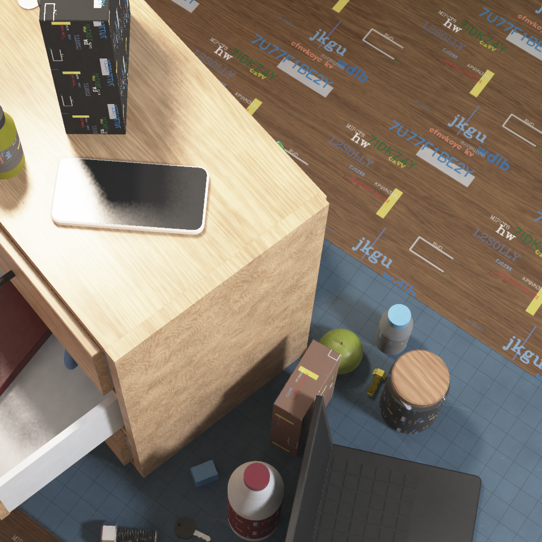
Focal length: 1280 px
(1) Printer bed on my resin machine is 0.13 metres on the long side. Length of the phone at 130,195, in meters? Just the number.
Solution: 0.16
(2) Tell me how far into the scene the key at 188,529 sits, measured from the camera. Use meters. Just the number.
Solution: 1.62
